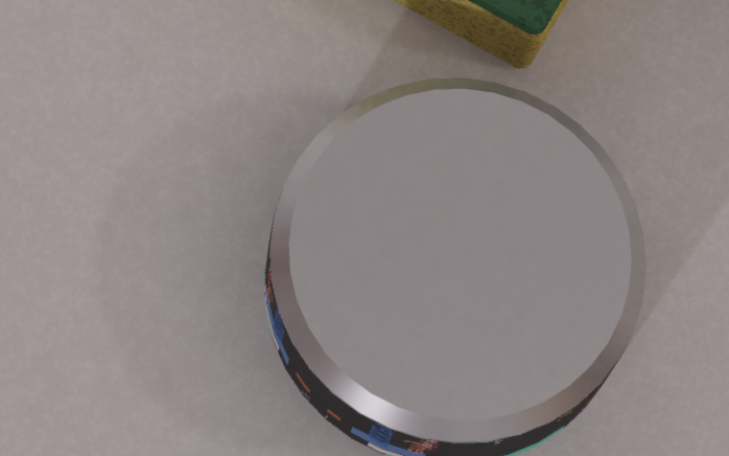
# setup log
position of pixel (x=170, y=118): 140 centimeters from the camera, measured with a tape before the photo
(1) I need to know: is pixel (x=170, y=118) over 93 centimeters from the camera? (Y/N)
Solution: Y
